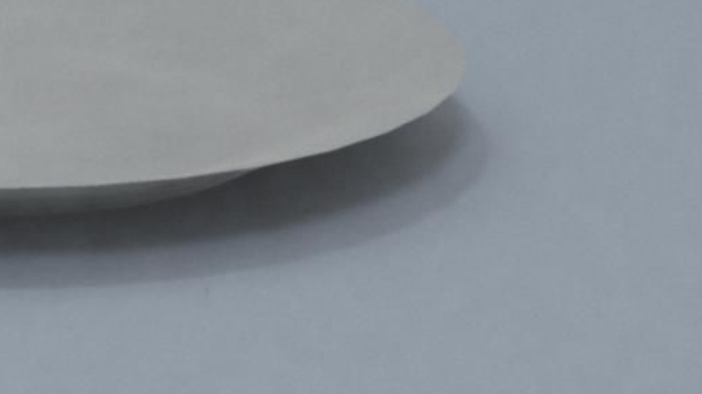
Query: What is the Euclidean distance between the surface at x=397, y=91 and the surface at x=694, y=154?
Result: 7.7 cm
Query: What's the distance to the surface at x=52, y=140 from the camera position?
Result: 88.3 cm
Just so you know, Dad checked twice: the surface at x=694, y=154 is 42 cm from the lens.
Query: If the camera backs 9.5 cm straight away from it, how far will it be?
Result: 51.5 cm
